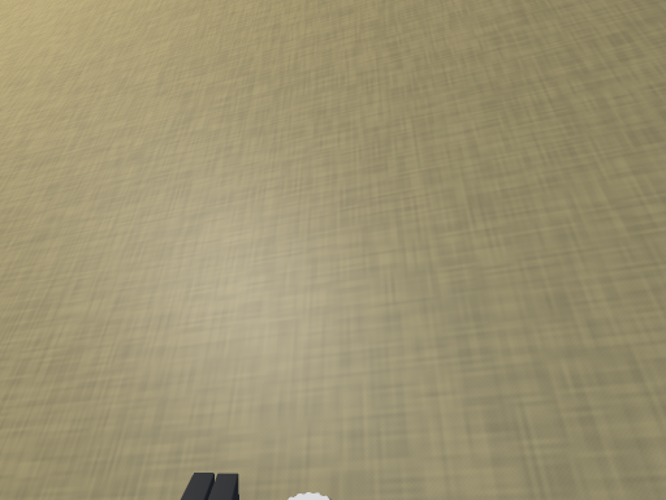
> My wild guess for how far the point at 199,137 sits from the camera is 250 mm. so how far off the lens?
about 257 mm
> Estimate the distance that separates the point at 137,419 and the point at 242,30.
about 267 mm
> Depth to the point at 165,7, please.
about 395 mm
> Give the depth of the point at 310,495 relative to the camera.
about 117 mm
